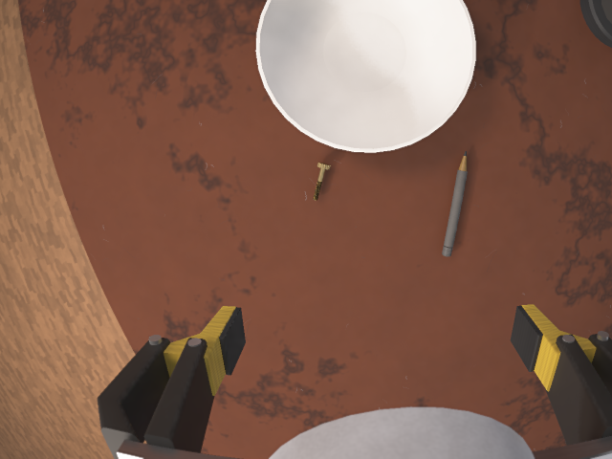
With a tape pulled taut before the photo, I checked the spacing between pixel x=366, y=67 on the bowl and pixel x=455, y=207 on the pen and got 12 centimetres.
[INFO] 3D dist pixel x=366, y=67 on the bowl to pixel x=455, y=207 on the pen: 12 centimetres
